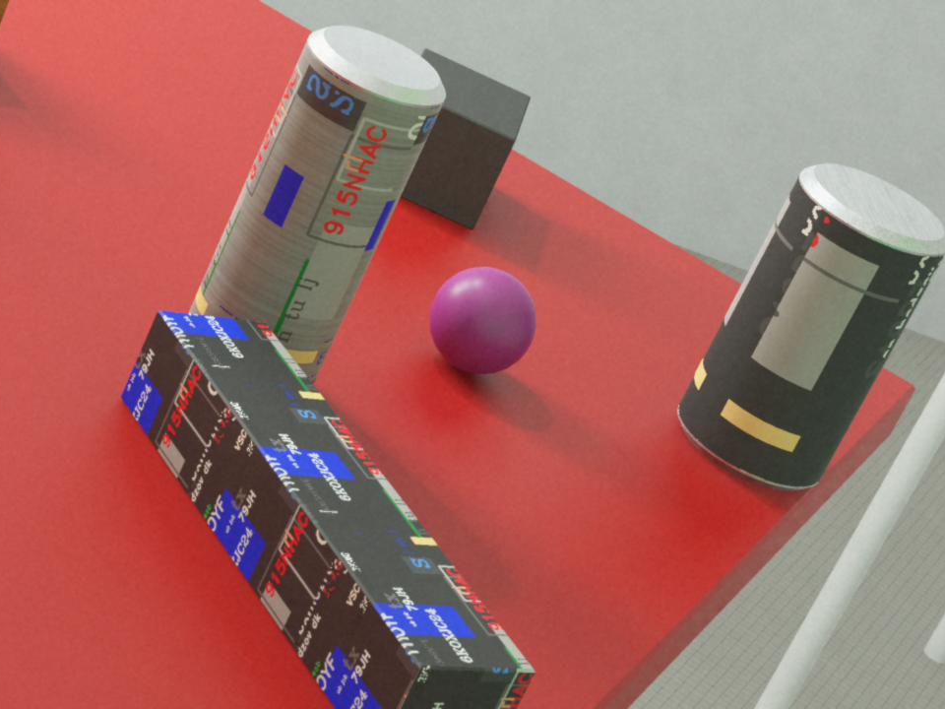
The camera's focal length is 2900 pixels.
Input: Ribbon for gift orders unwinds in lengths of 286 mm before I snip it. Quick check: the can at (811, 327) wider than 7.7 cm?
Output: no
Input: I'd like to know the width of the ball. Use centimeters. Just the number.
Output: 4.2
